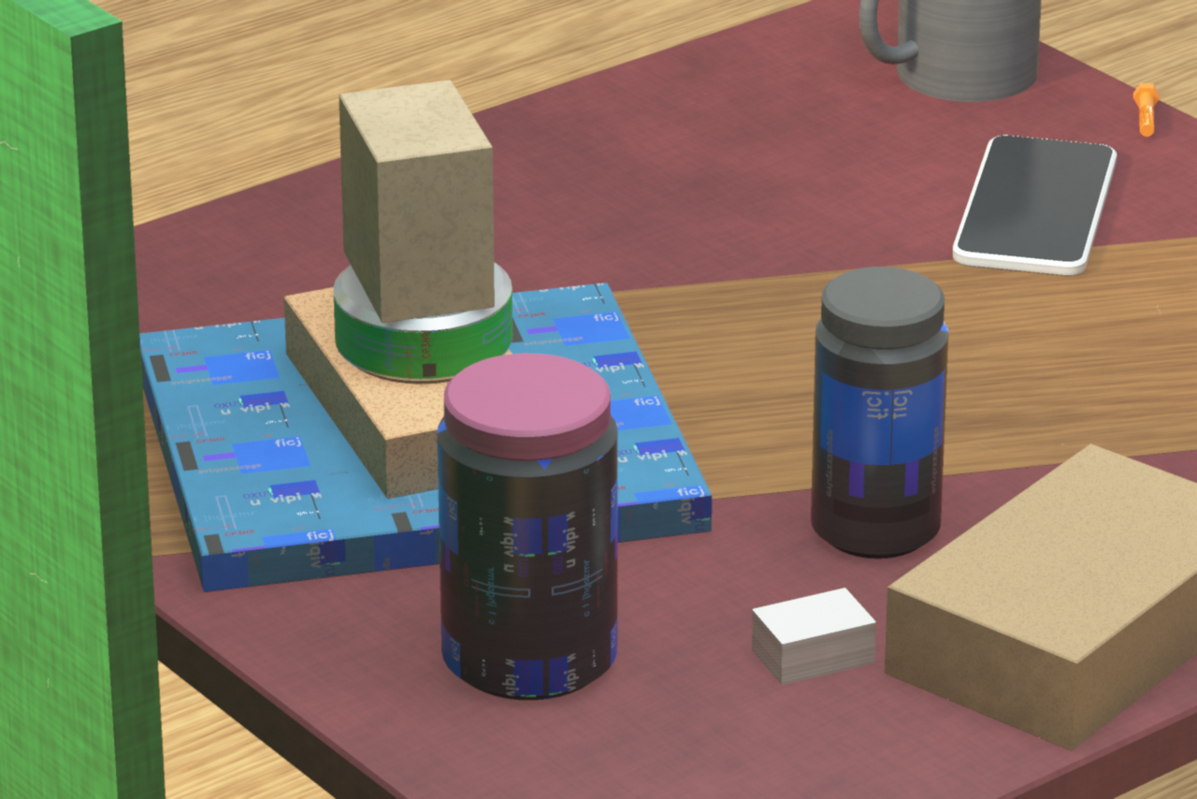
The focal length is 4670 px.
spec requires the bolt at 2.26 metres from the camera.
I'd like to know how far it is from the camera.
2.57 metres.
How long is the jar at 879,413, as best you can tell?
0.14 metres.
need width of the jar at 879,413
0.06 metres.
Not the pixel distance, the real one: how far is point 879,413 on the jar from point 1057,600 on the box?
0.13 metres.
